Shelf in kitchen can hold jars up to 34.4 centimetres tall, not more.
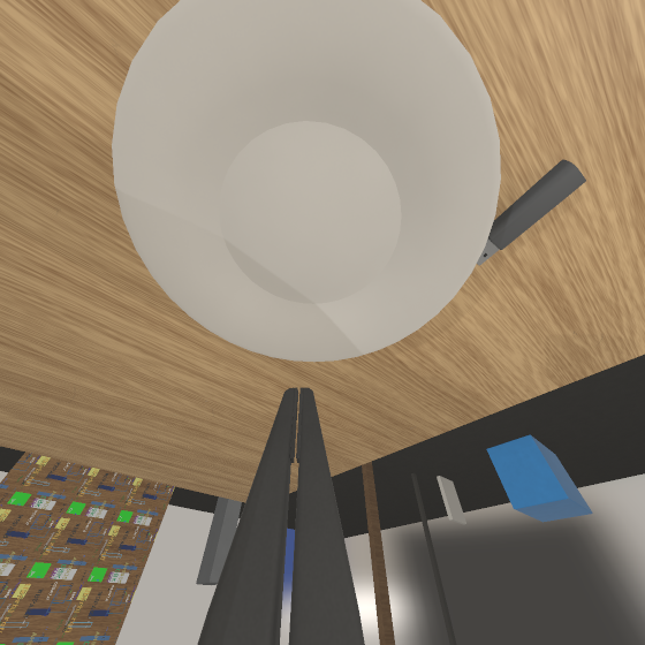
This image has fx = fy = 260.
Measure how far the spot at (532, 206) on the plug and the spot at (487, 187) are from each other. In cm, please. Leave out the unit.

3.4

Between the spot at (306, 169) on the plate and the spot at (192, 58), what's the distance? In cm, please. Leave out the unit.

5

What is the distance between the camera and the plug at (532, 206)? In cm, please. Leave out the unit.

12.1

